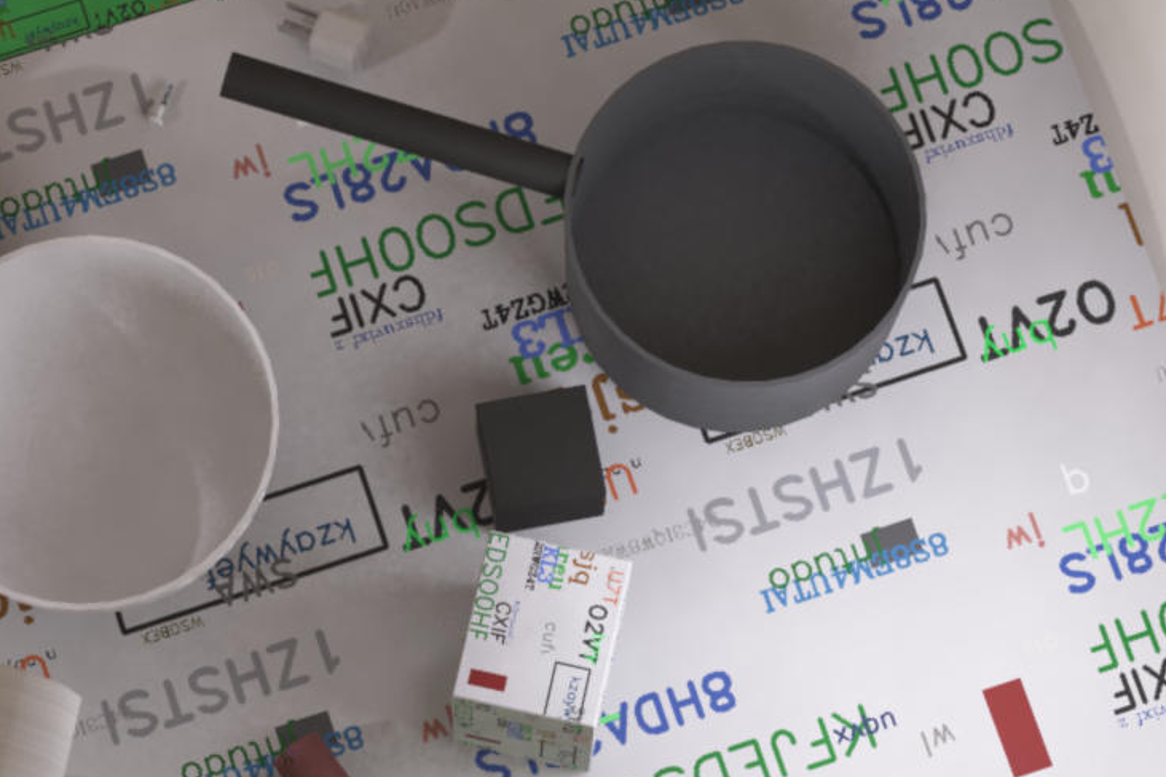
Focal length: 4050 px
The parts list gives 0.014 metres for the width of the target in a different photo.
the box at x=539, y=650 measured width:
0.07 metres
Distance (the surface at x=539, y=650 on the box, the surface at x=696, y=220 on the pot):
0.28 metres
